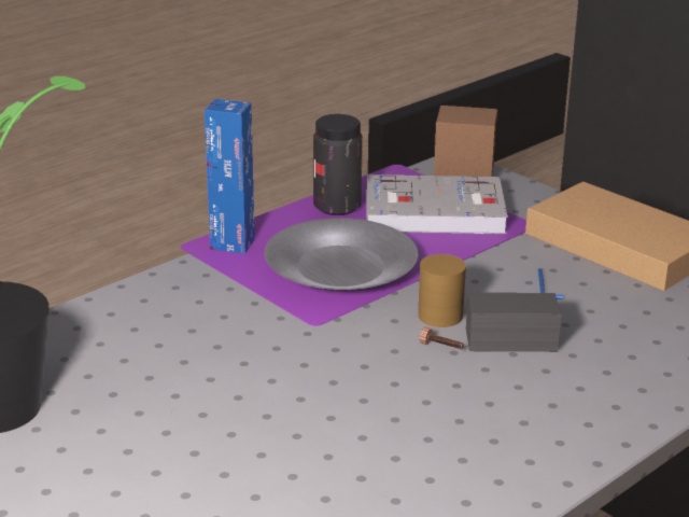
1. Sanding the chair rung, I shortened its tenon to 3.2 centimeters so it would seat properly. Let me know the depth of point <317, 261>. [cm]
162
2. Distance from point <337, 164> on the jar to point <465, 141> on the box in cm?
20
